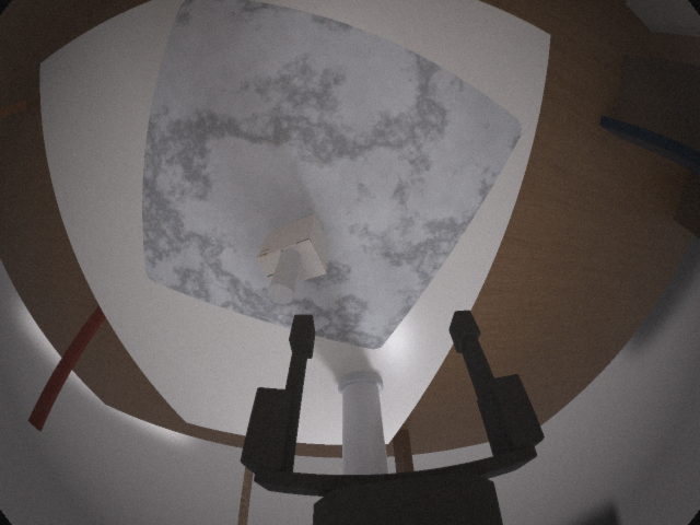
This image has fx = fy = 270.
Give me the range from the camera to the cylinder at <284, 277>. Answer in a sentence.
It's about 21.4 centimetres away.
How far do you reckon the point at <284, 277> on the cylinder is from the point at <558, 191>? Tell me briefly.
160.2 centimetres
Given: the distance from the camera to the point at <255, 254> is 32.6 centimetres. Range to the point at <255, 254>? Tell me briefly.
According to the information above, 32.6 centimetres.
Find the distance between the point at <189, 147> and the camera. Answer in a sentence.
It's 24.3 centimetres away.
